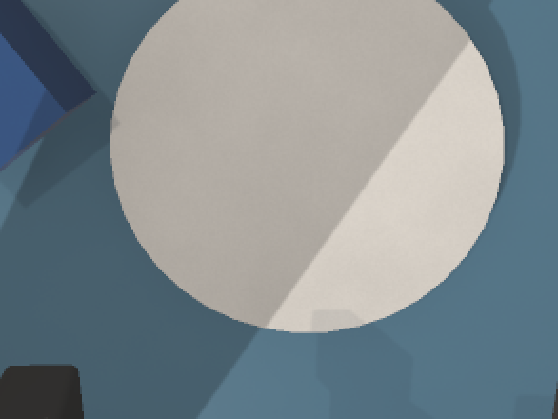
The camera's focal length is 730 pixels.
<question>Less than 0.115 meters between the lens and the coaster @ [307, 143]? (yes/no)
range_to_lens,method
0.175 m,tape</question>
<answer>no</answer>
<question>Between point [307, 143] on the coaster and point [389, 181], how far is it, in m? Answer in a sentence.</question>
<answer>From point [307, 143] on the coaster to point [389, 181] it is 0.021 meters.</answer>
